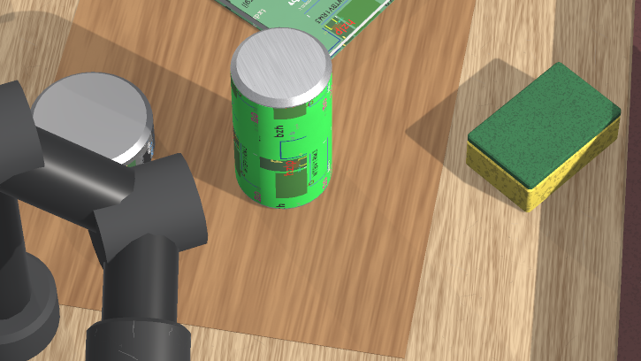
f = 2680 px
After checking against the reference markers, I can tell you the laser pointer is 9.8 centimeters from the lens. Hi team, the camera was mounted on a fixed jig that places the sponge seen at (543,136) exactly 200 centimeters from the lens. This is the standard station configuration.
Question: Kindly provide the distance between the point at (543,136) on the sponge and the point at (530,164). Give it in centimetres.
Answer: 3 centimeters

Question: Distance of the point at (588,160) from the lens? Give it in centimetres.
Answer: 203 centimeters

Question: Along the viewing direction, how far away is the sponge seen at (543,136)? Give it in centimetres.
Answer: 200 centimeters

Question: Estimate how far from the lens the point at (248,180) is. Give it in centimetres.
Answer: 199 centimeters

